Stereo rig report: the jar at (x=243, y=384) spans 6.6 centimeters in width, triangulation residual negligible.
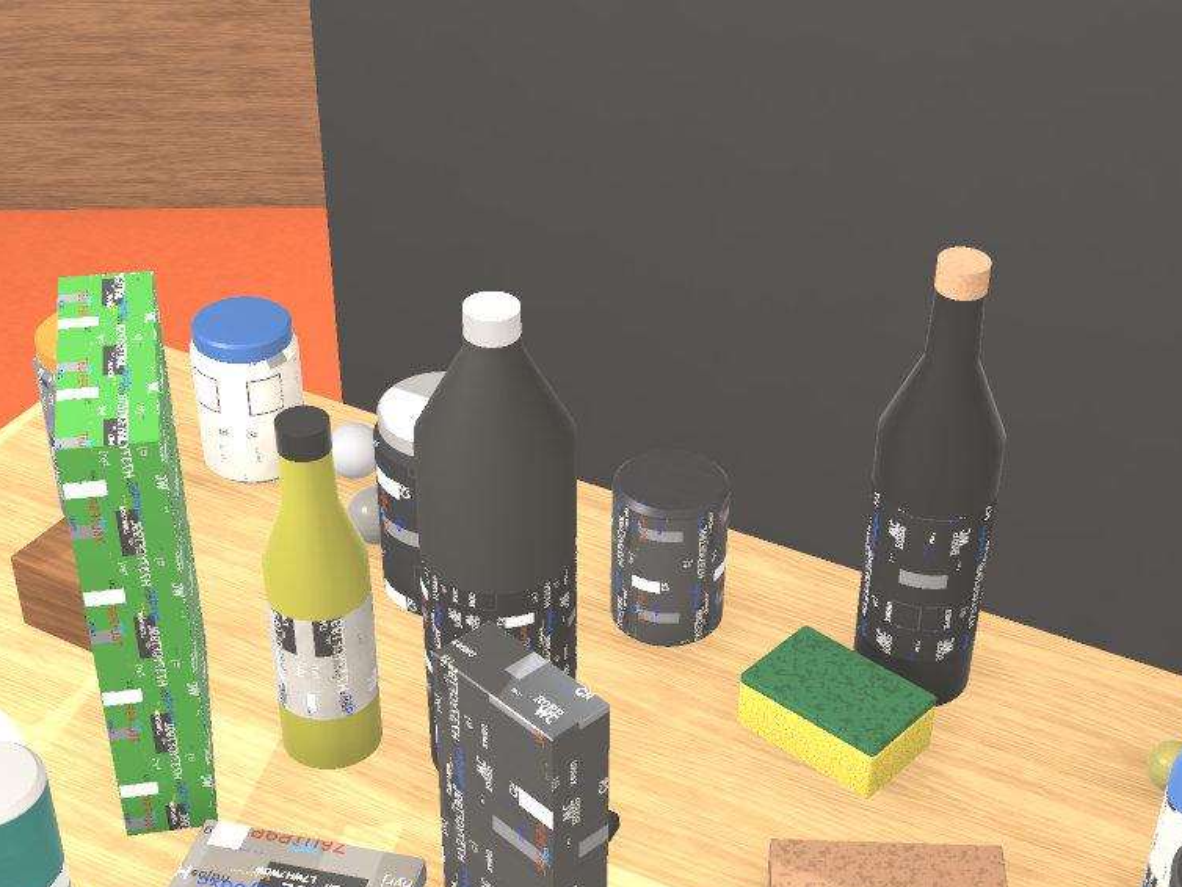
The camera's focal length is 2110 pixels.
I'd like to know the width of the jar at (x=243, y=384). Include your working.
Real size = 6.6 cm (as stated)
No estimate is needed, so the answer is 6.6 cm.
